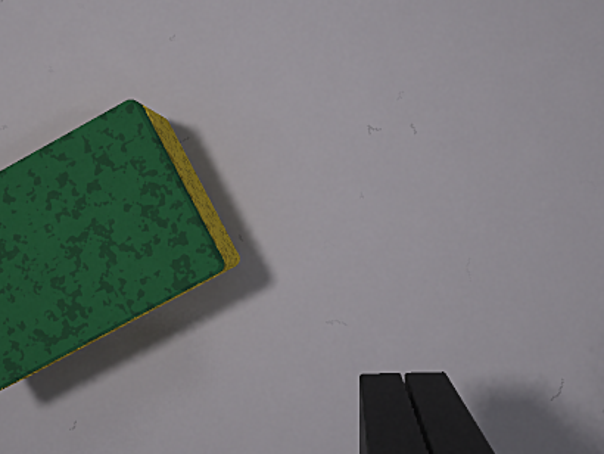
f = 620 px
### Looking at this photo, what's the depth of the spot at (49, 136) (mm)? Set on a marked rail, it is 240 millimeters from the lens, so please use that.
240

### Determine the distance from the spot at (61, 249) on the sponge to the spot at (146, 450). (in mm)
88

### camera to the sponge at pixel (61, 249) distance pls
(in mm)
202

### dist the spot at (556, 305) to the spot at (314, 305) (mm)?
89

